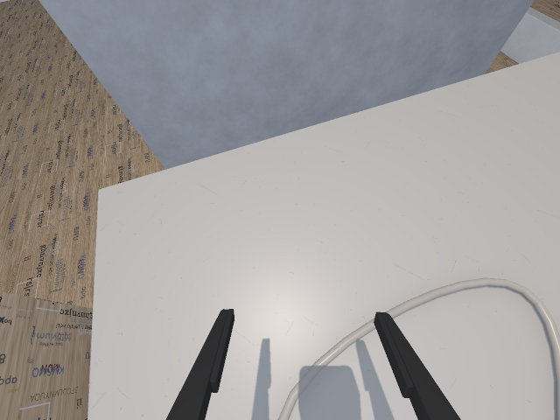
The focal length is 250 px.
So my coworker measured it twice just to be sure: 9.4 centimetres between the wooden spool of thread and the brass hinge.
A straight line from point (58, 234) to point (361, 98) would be 157.4 centimetres long.
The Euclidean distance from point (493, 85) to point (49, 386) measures 83.6 centimetres.
